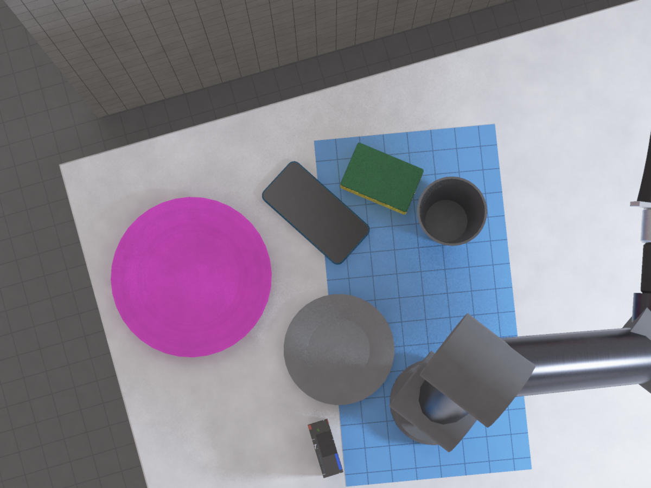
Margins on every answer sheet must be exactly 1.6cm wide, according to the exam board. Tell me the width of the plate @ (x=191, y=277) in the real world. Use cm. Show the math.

Depth ≈ 202.9 cm
Endpoints: (119, 313), (262, 241)
Apparent size = √((262 - 119)² + (313 - 241)²) = 160 px
Focal length ≈ 1510 px
Actual size = depth × apparent size / focal length = 202.9 × 160 / 1510 = 21.5 cm
